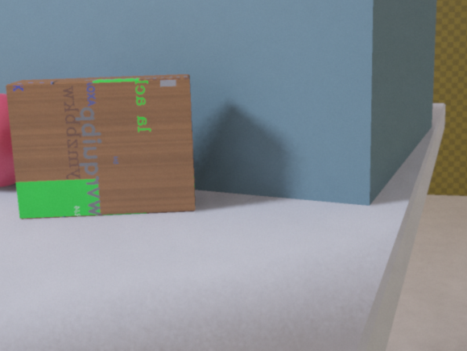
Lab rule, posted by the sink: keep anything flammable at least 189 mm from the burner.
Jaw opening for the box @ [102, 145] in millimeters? 87 mm
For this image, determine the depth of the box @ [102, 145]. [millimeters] 297 mm
